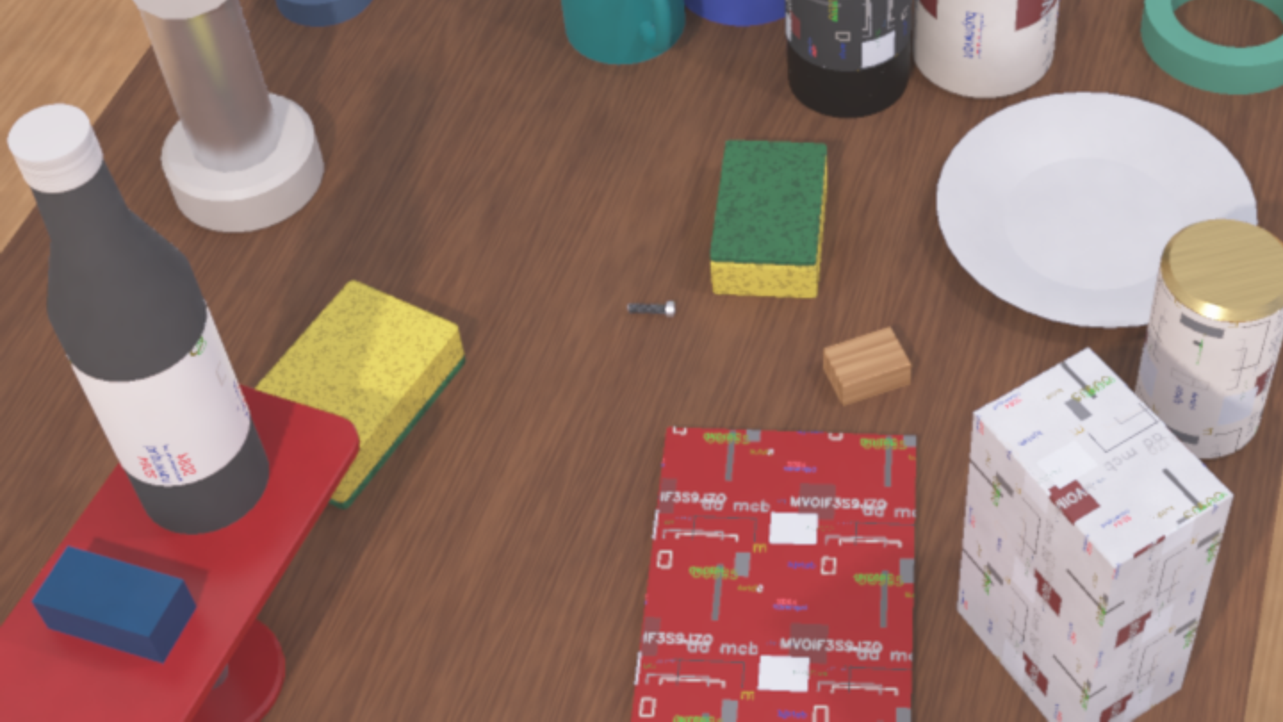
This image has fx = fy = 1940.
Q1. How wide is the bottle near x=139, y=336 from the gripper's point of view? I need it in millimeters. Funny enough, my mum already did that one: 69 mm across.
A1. 69 mm

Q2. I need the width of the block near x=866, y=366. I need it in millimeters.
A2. 51 mm

